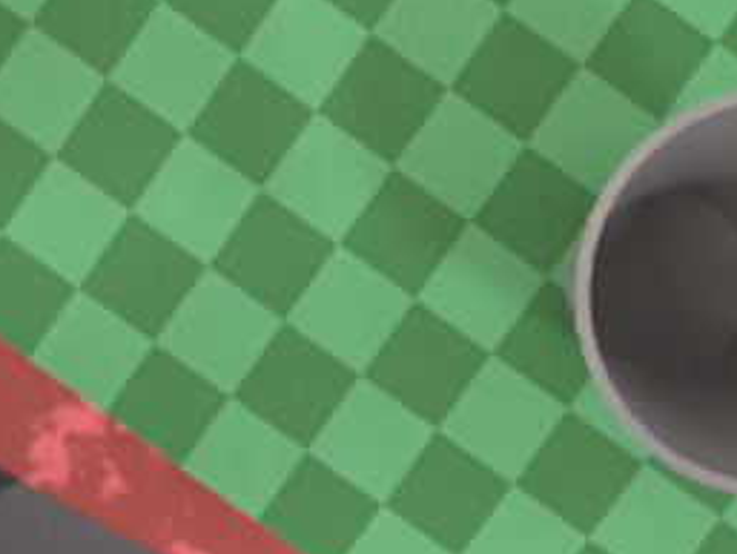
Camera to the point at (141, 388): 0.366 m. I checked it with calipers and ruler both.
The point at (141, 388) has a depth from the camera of 0.366 m.
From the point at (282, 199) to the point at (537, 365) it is 0.107 m.
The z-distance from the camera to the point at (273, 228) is 0.362 m.
